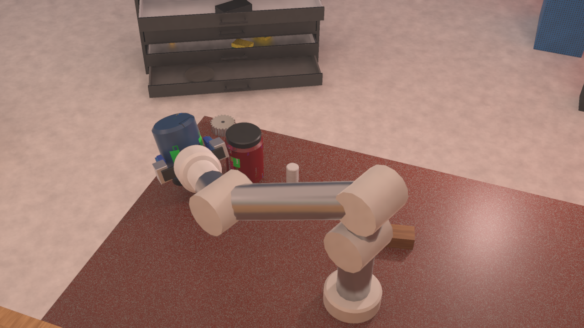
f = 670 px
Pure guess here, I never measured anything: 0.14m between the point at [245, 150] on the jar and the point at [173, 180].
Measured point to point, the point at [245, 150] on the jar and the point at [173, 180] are 0.15m apart.
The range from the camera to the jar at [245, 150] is 1.284m.
